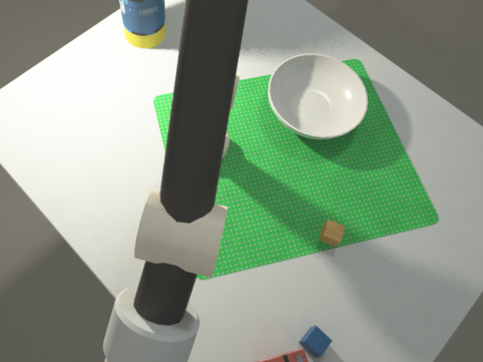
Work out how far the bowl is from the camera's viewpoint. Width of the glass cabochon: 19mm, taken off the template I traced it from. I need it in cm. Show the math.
Real size ≈ 18.3 cm
Endpoints: (268, 96), (367, 96)
Size in the image = 367 - 268 = 99 px
Focal length ≈ 450 px
Distance = focal length × real size / size in the image = 450 × 18.3 / 99 = 83.2 cm
